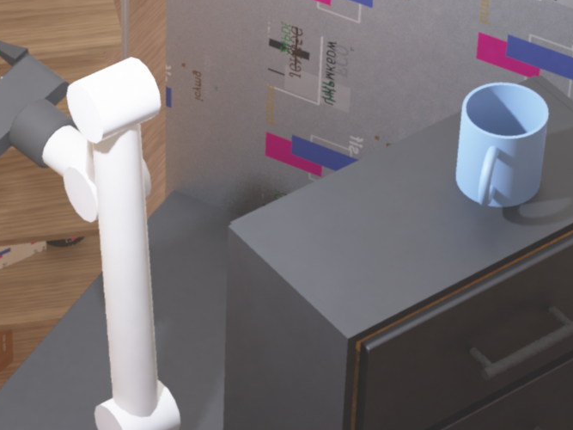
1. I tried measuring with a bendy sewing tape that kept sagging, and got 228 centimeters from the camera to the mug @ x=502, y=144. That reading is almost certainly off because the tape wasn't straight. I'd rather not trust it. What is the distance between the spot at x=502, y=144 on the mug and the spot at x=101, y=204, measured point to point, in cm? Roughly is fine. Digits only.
42
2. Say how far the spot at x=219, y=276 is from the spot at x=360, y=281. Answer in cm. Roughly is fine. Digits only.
73
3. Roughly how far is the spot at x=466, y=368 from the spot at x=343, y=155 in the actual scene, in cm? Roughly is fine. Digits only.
62
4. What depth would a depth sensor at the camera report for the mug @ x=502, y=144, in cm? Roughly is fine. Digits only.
268
